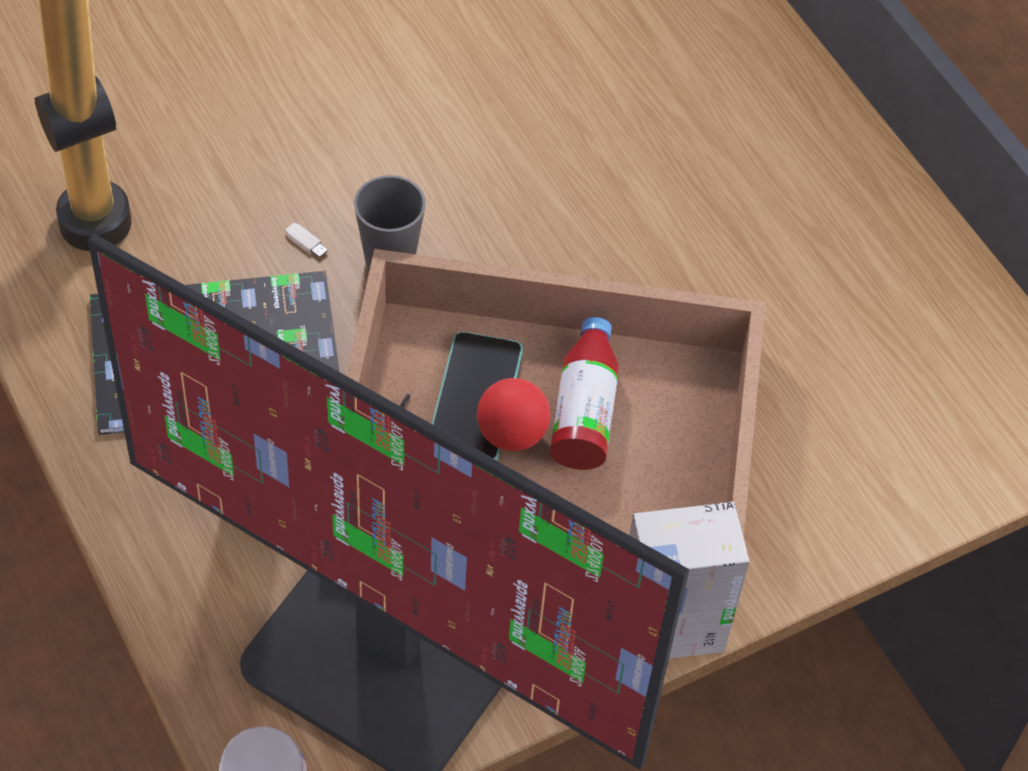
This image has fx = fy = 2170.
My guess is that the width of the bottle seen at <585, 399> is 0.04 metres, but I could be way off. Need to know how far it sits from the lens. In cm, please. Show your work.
True span ≈ 5.5 cm
Endpoints: (559, 389), (615, 397)
Span in pixels = sqrt((615 - 559)^2 + (397 - 389)^2) = 57 px
Depth = focal length * true span / span in pixels = 2170 * 5.5 / 57 = 209.4 cm
